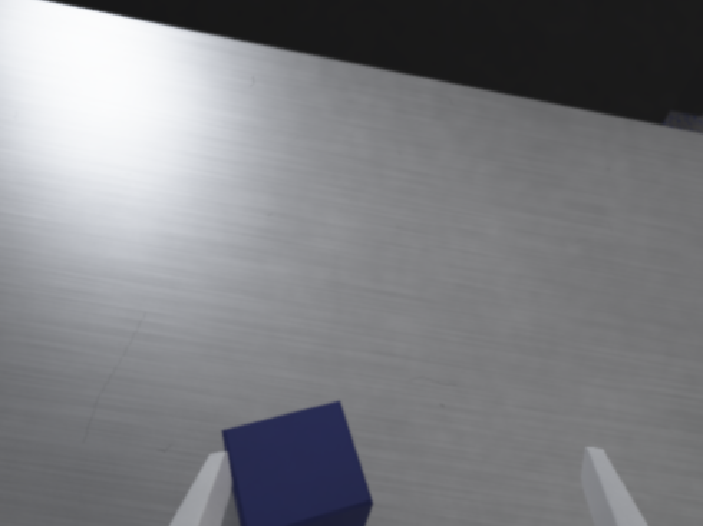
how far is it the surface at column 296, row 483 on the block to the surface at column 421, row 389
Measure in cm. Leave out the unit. 5.8
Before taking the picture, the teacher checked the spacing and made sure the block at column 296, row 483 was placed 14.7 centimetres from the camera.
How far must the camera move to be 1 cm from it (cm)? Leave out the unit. 13.7
